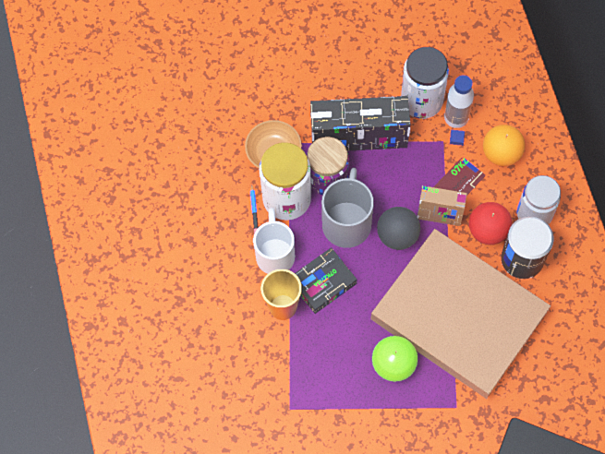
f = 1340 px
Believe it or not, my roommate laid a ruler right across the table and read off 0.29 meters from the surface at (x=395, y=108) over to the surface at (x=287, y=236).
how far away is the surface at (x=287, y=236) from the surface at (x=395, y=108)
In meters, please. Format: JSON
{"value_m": 0.29}
